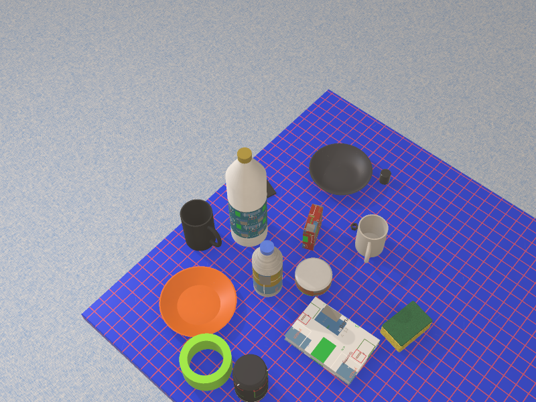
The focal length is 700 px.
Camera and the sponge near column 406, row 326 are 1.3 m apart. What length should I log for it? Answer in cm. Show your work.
Depth ≈ 130.0 cm (given)
Opposite edges: (388, 340), (423, 311)
Size in the image = √((423 - 388)² + (340 - 311)²) = 45 px
Physical size = depth × size in the image / focal length = 130.0 × 45 / 700 = 8.4 cm
